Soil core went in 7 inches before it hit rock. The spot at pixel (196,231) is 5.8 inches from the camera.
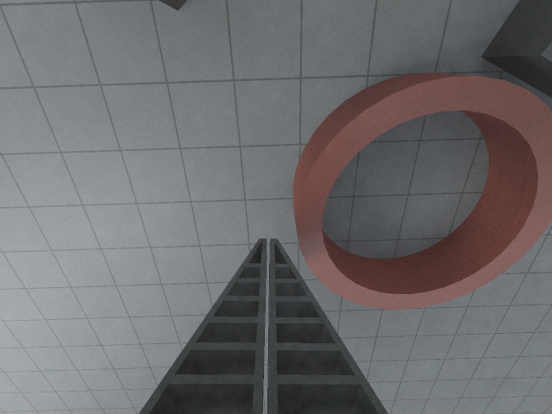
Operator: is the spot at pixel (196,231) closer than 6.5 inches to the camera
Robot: yep
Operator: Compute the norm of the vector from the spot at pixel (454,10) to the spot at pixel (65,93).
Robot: 6.3 inches
